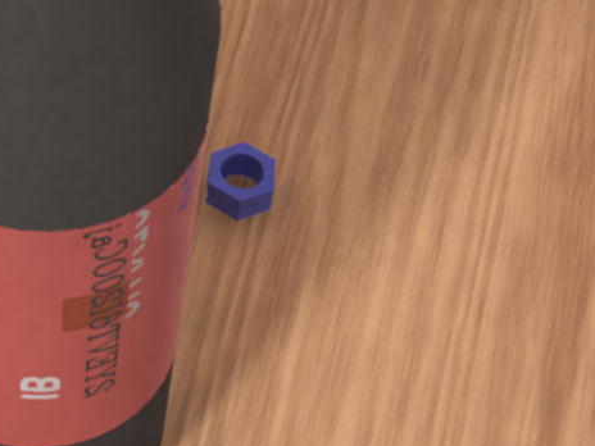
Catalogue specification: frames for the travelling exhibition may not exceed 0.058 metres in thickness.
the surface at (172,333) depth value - 0.393 metres
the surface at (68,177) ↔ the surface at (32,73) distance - 0.022 metres
